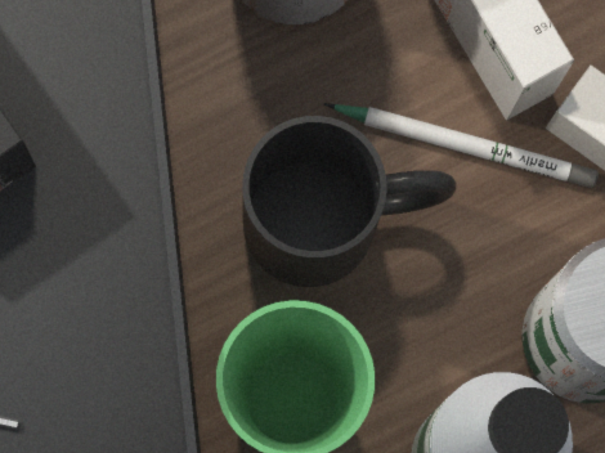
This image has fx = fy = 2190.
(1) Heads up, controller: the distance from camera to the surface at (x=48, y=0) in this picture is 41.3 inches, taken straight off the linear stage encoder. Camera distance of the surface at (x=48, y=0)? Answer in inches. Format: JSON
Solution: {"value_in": 41.3}
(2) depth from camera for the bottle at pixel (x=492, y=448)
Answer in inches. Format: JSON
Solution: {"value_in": 32.6}
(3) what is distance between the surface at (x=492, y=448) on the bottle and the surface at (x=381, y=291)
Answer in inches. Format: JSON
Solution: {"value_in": 8.4}
